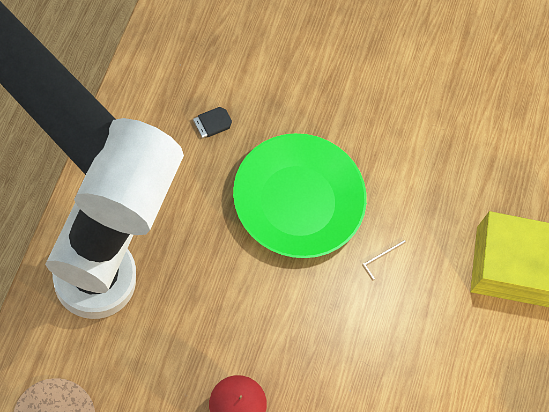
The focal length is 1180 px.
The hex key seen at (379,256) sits 146.7 cm from the camera.
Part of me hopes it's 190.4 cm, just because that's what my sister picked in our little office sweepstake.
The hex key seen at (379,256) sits 146.7 cm from the camera.
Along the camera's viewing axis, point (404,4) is 161 cm out.
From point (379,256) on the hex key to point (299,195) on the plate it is 12.5 cm.
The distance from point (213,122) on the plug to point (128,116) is 10.8 cm.
